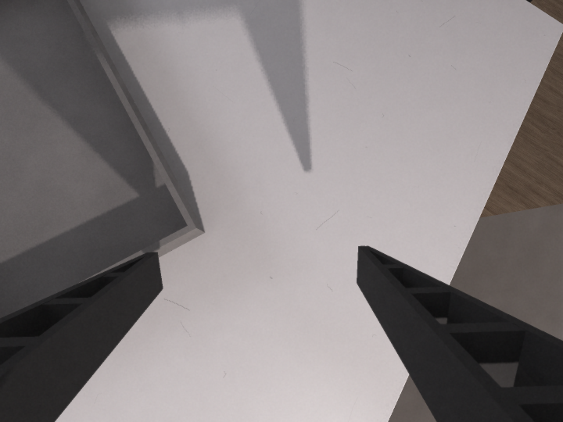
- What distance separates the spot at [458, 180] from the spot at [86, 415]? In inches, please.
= 10.3
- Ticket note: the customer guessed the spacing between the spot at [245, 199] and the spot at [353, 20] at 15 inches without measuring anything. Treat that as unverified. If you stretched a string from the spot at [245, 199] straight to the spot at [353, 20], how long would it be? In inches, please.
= 6.4
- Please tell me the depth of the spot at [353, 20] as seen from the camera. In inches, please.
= 7.6
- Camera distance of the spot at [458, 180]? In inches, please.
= 7
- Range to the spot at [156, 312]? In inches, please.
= 5.6
